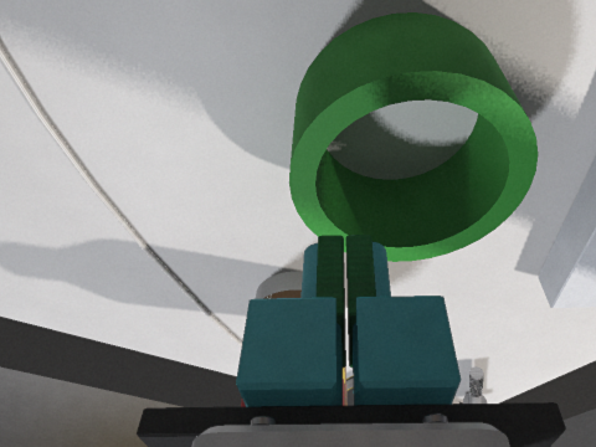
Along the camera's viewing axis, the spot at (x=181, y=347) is 0.37m out.
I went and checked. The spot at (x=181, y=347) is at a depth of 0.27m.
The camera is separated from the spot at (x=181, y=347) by 0.27m.
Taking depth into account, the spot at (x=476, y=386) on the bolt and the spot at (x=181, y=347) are 0.18m apart.
